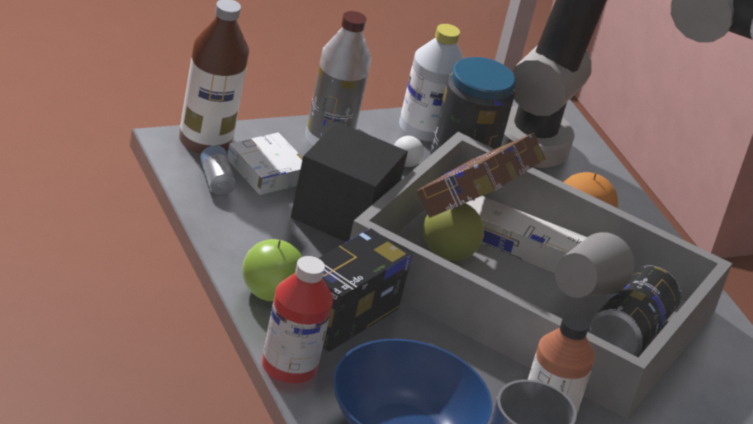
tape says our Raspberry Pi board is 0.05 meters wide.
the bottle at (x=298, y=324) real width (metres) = 0.06
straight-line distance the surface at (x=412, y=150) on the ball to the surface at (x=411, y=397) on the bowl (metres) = 0.45
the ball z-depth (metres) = 2.68
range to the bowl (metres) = 2.33
